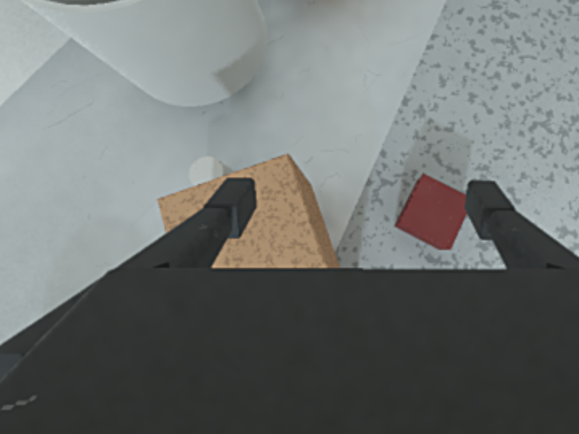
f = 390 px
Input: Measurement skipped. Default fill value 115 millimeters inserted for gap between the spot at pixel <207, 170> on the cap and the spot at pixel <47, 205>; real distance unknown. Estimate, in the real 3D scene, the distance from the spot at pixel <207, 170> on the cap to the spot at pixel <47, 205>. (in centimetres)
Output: 9.5
